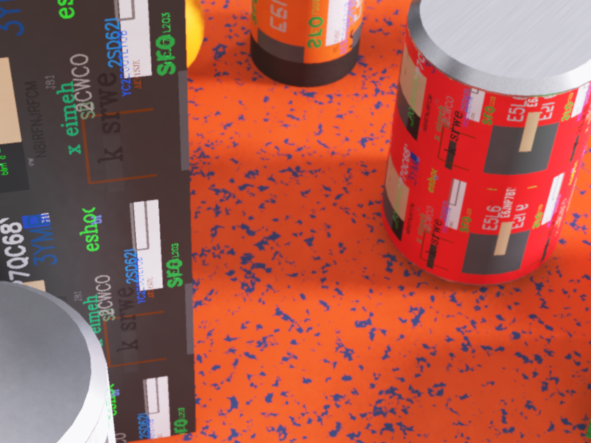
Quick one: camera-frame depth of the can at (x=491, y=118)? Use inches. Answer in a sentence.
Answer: I'd say 17.5 inches.
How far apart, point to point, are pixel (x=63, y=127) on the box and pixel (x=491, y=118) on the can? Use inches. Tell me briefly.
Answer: Roughly 6.6 inches.
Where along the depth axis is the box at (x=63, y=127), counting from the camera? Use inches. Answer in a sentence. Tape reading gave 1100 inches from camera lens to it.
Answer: About 13.4 inches, going by the photo. Is 1100 inches a typo?
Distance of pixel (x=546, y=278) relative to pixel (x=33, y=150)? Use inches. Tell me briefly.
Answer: roughly 9.8 inches
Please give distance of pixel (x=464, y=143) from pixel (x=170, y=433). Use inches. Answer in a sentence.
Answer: That's roughly 5.8 inches.
